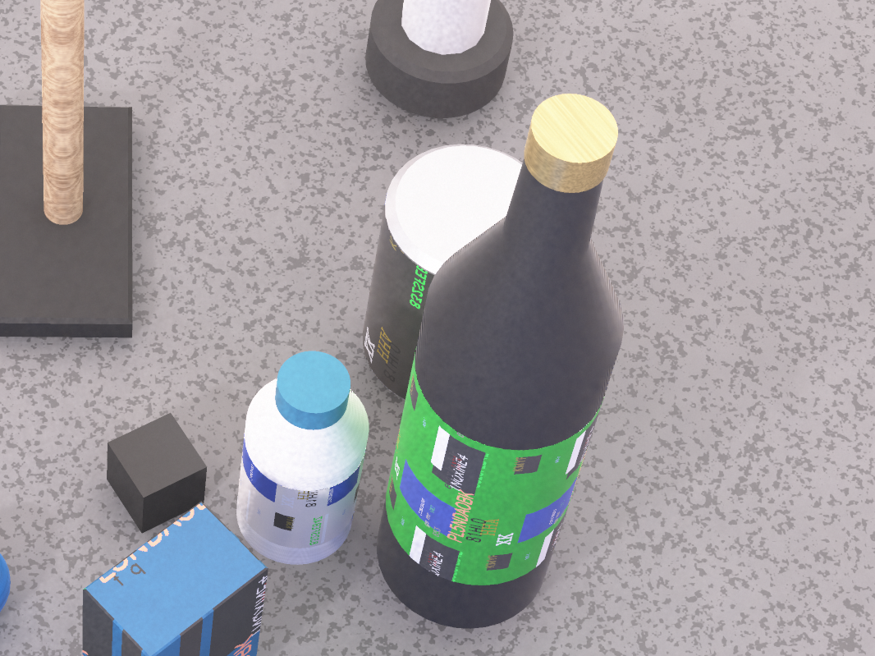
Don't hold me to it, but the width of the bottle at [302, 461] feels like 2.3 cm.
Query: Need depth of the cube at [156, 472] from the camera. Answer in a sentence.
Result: The depth of the cube at [156, 472] is 108.5 cm.
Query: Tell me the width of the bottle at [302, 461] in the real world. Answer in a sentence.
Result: The bottle at [302, 461] measures 5 cm across.
